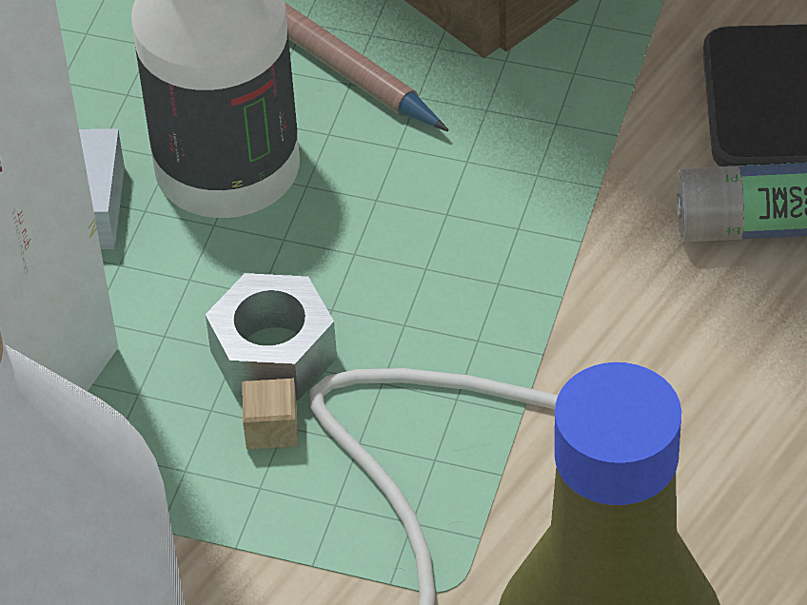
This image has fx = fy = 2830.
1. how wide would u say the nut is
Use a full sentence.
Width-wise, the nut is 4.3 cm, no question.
The width across the nut works out to 4.3 cm.
